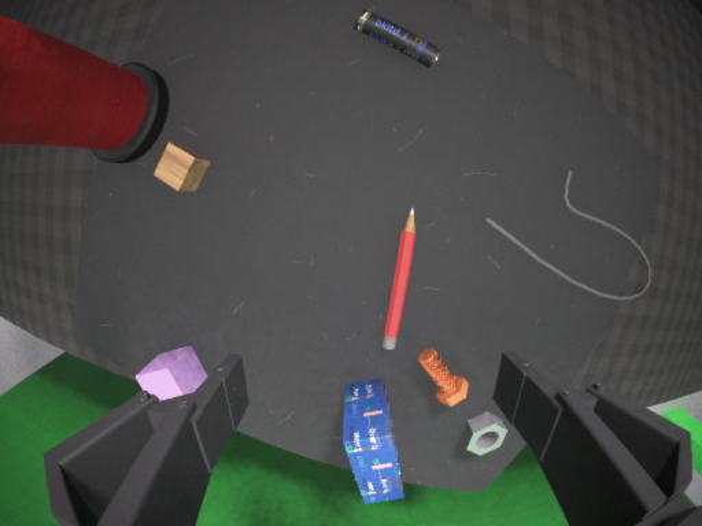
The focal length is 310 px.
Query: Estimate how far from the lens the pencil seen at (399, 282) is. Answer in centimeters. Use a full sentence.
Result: Measured from the camera, the pencil seen at (399, 282) is 22.5 cm away.
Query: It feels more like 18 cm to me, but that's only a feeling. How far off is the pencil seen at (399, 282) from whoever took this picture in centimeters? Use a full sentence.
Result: The pencil seen at (399, 282) is at a depth of 22.5 cm.
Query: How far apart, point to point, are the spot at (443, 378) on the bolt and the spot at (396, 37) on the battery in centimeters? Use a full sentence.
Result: The straight-line distance between the spot at (443, 378) on the bolt and the spot at (396, 37) on the battery is 26.4 cm.
